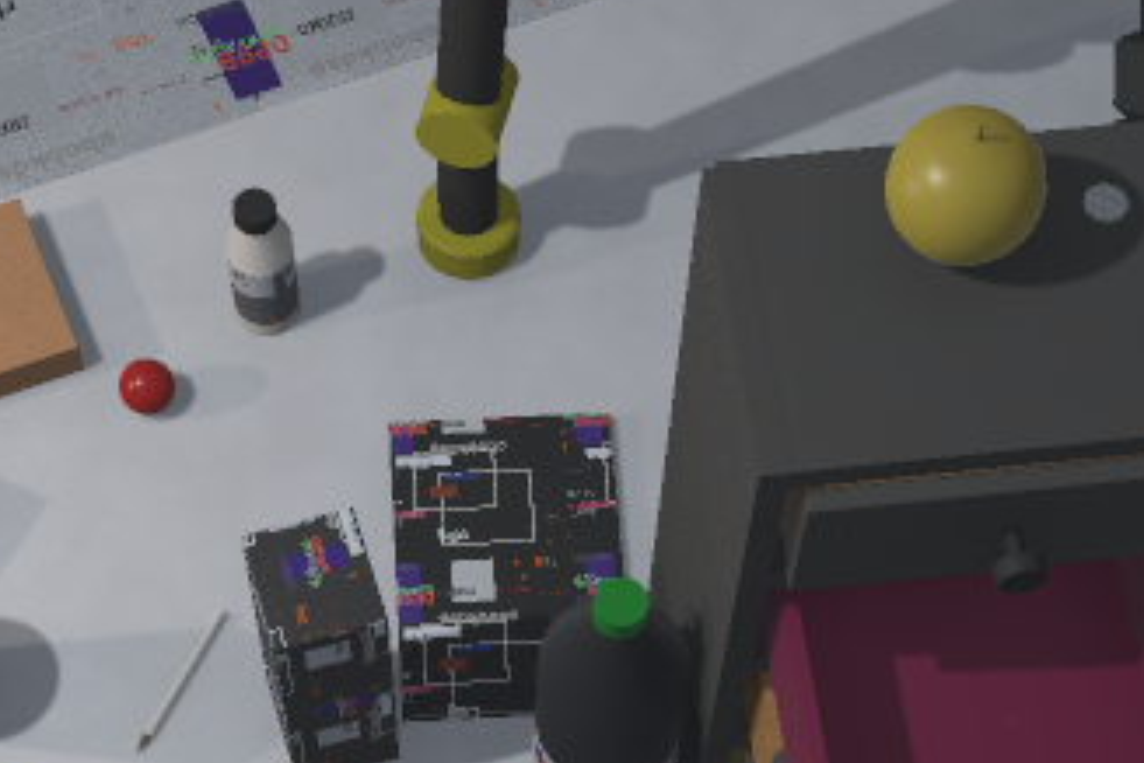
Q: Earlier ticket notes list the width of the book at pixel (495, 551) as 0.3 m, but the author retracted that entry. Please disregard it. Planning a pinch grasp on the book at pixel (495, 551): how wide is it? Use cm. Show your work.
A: Depth ≈ 171.9 cm
Edges: (395, 572), (619, 561)
Apparent size = √((619 − 395)² + (572 − 561)²) = 224 px
Focal length ≈ 2520 px
Real size = depth × apparent size / focal length = 171.9 × 224 / 2520 = 15.3 cm
